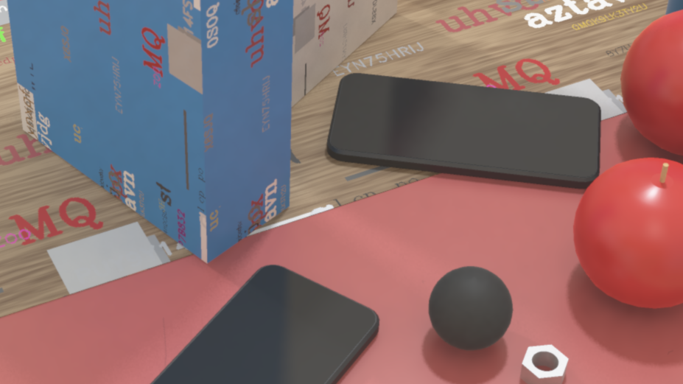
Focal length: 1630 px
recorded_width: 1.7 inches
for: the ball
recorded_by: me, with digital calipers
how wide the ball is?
1.7 inches.

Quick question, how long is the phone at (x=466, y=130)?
6.4 inches.

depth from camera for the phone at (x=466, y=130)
38.8 inches.

